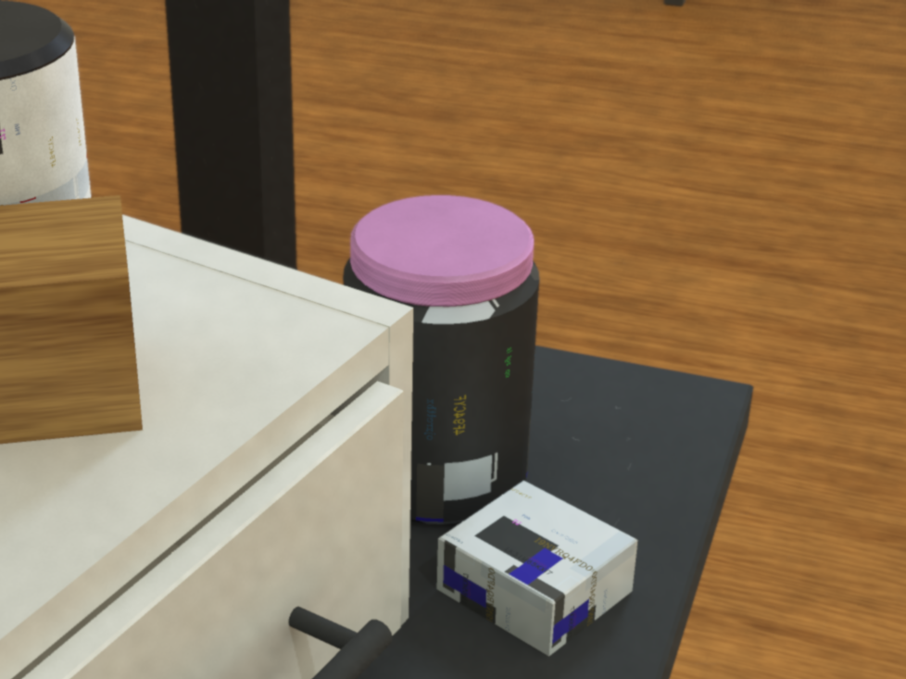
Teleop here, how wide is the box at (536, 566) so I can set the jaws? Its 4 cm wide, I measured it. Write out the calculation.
Actual size = 4.0 cm (your figure)
So the width is 4.0 cm.
